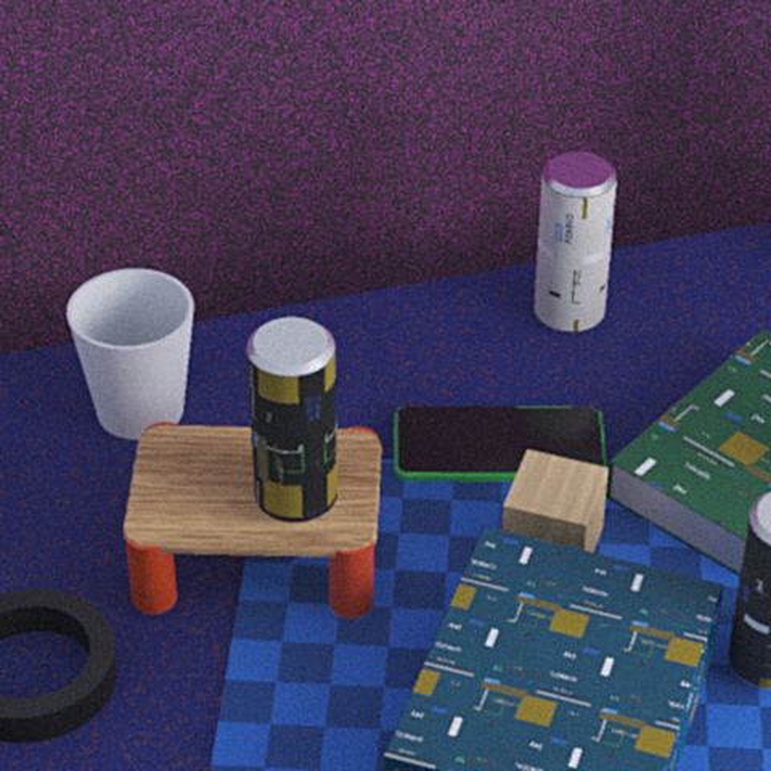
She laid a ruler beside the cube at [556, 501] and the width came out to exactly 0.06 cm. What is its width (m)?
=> 0.06 cm can't be right. It looks like about 0.06 m.
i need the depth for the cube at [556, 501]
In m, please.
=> roughly 1.45 m
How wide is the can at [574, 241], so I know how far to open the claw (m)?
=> roughly 0.05 m
